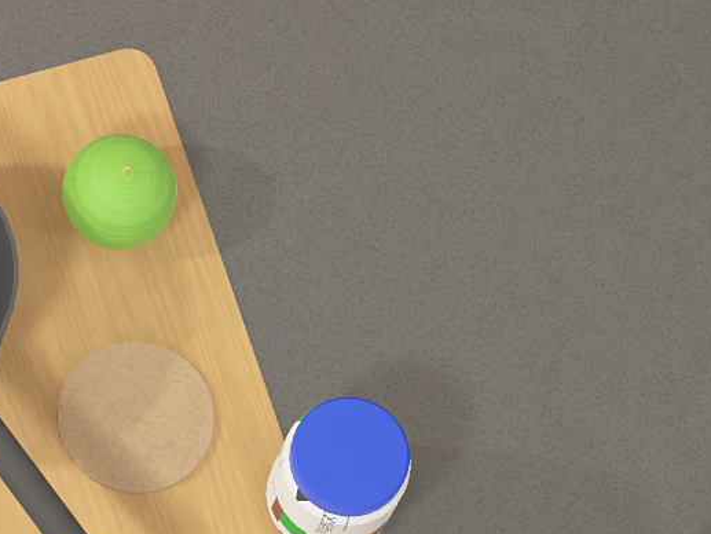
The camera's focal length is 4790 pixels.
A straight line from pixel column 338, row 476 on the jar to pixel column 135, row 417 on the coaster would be 16 cm long.
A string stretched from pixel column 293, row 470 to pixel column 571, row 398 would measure 23 cm.
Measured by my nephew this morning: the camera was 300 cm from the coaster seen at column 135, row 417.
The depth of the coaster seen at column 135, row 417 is 300 cm.
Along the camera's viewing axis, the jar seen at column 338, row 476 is 291 cm out.
